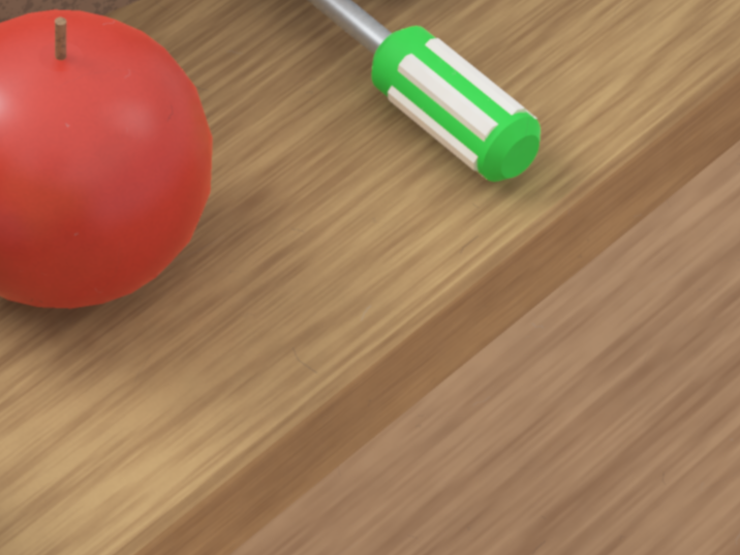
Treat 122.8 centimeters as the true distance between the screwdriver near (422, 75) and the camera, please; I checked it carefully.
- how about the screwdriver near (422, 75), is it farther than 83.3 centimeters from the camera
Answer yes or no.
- yes
